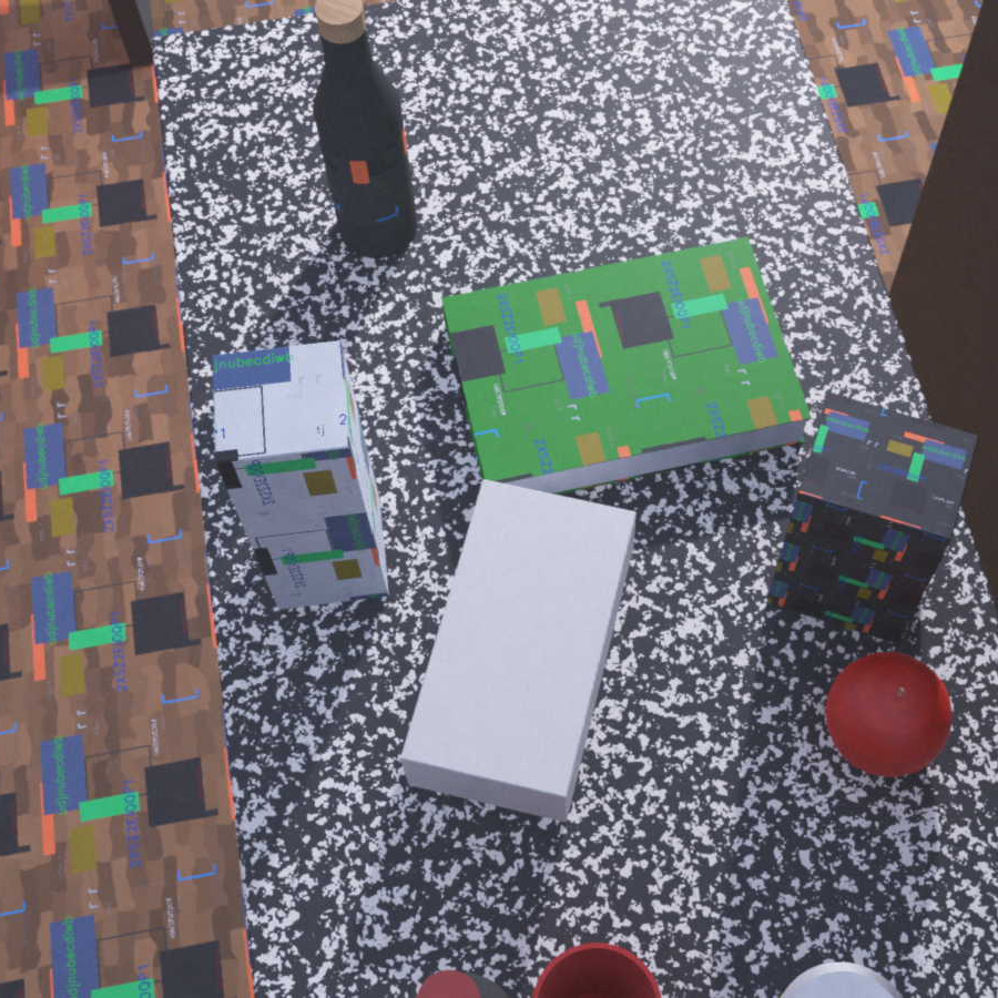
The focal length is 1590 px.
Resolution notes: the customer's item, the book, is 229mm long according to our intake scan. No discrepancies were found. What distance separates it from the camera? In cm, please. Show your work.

Real span ≈ 22.9 cm (as stated)
Endpoints: (465, 403), (781, 336)
Span in pixels = √((781 - 465)² + (403 - 336)²) = 323 px
Depth = focal length × real span / span in pixels = 1590 × 22.9 / 323 = 112.7 cm
